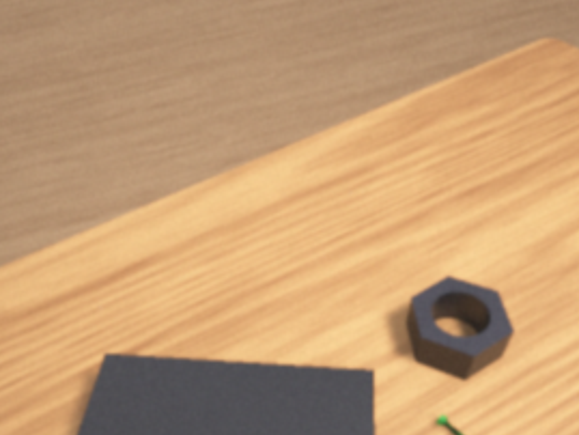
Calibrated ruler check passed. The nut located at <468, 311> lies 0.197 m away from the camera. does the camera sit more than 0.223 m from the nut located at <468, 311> no
